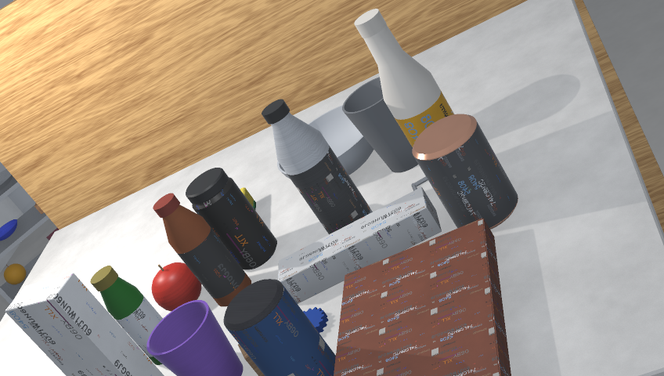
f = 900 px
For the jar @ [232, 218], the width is 56 millimetres.
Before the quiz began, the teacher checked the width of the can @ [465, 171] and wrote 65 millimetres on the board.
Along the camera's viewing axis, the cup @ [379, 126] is 1006 millimetres out.
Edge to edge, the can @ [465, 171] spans 65 millimetres.
